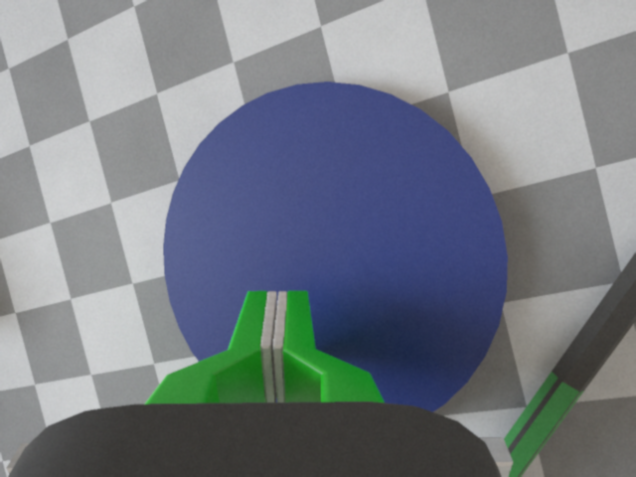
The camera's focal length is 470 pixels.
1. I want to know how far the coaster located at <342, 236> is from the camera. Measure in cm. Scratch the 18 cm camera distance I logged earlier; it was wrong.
12.9
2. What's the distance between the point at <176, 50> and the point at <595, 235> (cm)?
12.9
